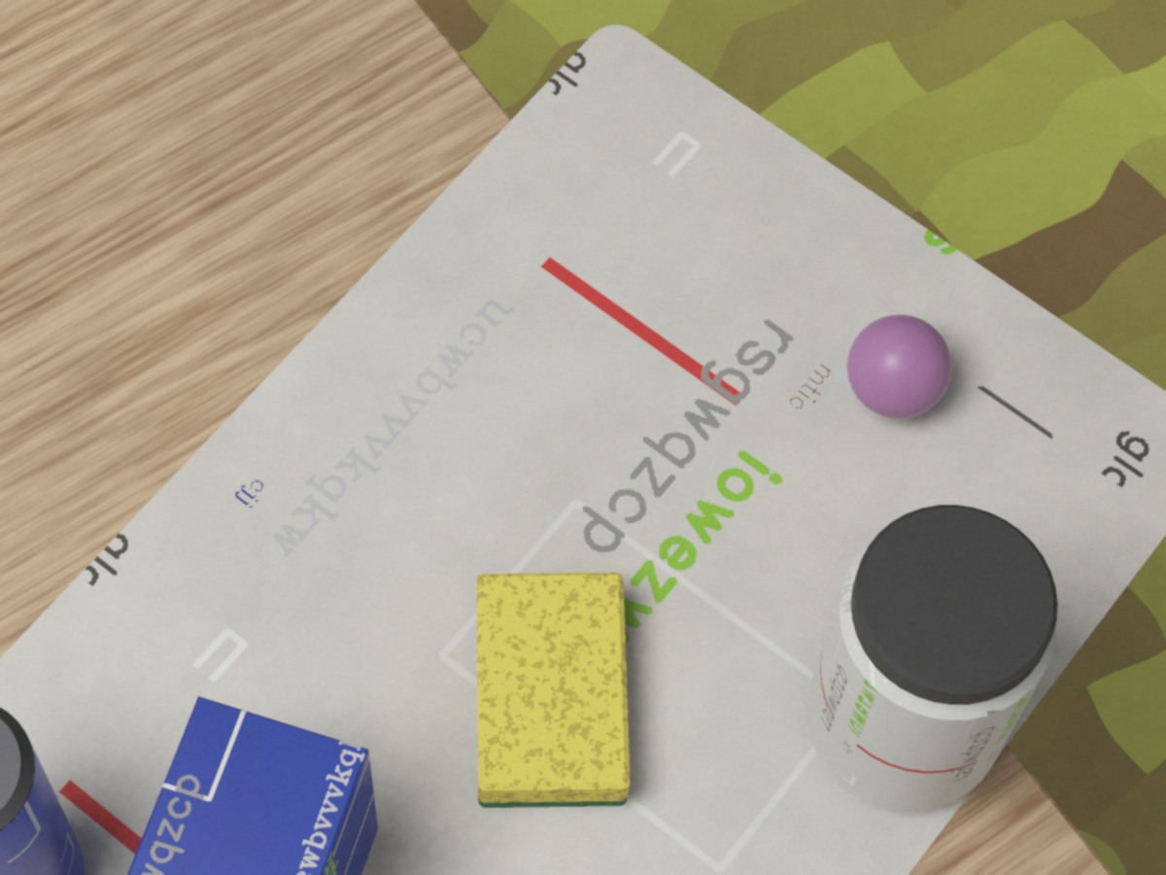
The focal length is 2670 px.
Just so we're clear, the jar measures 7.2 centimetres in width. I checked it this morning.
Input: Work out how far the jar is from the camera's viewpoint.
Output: 88.3 centimetres.
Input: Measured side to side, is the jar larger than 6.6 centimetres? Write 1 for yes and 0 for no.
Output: 1
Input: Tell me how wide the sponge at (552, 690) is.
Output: 5.5 centimetres.
